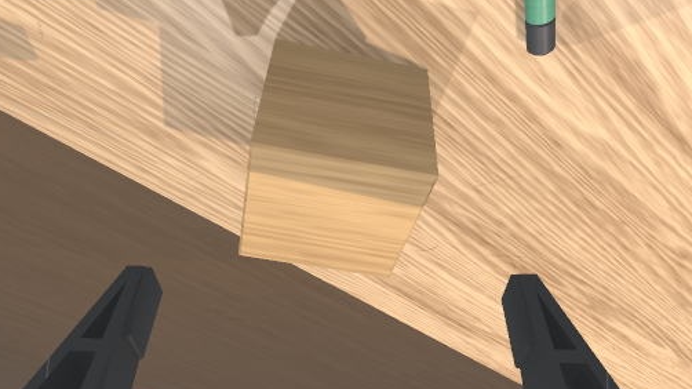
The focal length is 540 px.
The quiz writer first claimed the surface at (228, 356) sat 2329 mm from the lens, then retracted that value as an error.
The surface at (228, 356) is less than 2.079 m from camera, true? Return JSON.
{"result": true}

